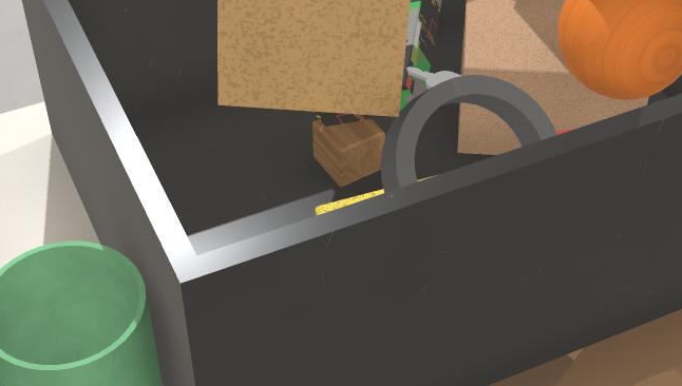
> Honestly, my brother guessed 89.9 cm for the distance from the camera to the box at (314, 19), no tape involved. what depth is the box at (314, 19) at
66.6 cm.
